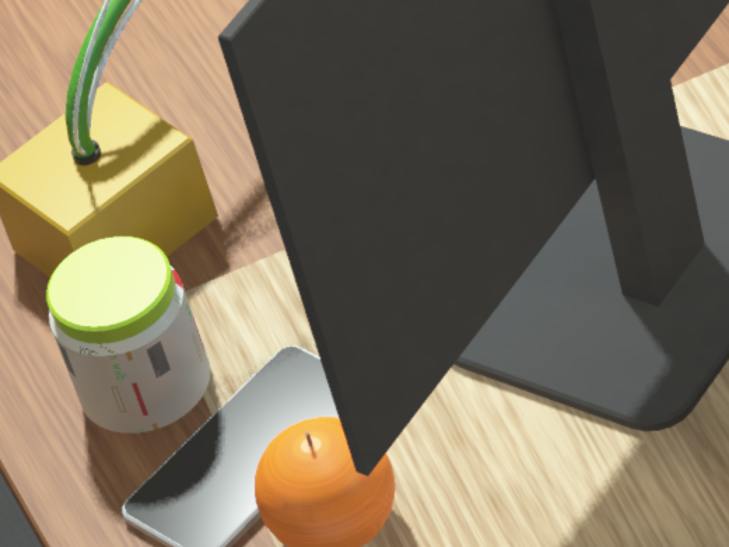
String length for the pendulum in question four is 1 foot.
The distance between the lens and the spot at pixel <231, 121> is 8.1 feet.
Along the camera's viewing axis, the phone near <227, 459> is 7.4 feet out.
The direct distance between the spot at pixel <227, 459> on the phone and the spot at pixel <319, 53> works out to 1.3 feet.
